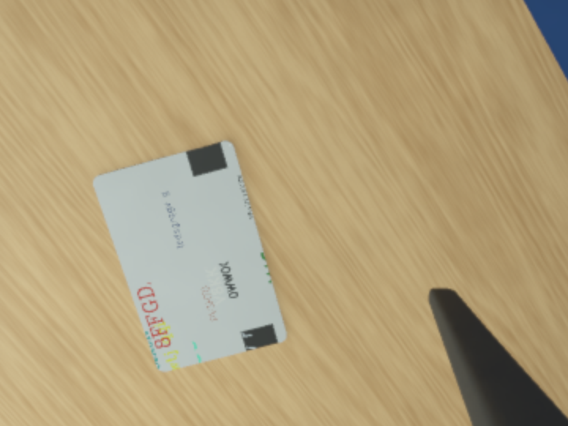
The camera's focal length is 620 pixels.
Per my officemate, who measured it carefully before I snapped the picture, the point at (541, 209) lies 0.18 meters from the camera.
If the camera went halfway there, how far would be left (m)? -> 0.09 meters
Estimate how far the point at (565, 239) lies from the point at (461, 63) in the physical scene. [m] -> 0.06 meters
